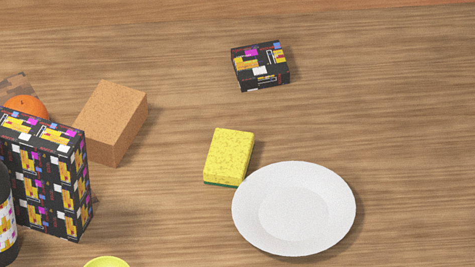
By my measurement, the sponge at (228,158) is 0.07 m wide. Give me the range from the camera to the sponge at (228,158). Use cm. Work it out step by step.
Actual span = 7.0 cm (as stated)
Edge pixels: (208, 152), (249, 163)
Span in pixels = √((249 - 208)² + (163 - 152)²) = 42 px
Focal length ≈ 2520 px
Depth = focal length × actual span / span in pixels = 2520 × 7.0 / 42 = 420.0 cm
